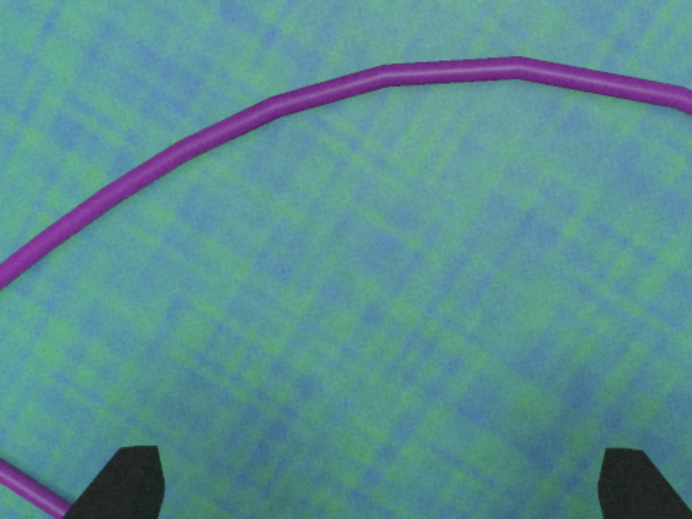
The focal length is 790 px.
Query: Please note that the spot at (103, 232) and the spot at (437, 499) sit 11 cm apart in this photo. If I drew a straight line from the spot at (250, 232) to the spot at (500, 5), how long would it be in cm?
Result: 8.1 cm
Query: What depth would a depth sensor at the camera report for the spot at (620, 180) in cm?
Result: 18.5 cm
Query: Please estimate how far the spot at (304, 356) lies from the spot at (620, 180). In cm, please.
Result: 8.9 cm
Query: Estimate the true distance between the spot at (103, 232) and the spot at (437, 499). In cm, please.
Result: 11 cm
